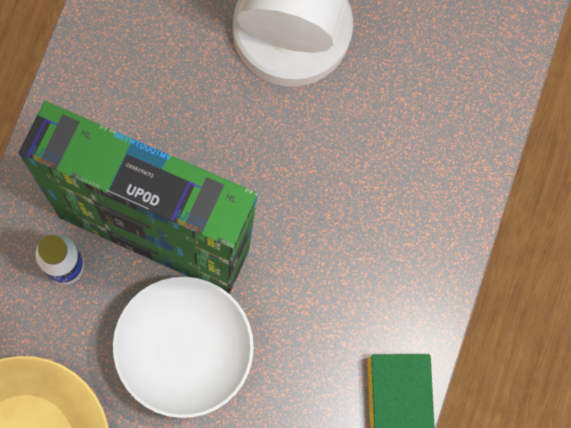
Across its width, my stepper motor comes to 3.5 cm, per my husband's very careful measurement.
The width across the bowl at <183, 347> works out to 15 cm.
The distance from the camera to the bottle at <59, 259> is 126 cm.
